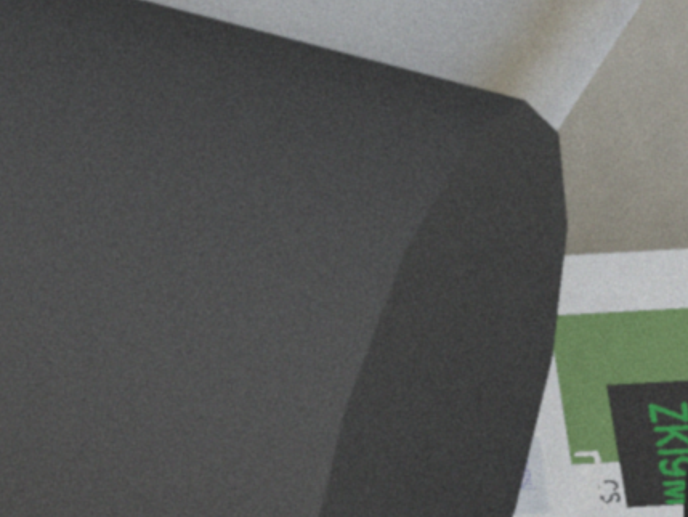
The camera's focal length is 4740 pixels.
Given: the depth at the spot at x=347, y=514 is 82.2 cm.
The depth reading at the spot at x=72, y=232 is 82.6 cm.
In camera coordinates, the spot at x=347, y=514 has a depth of 82.2 cm.
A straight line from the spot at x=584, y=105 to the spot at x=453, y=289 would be 137.9 cm long.
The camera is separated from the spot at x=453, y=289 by 84.9 cm.
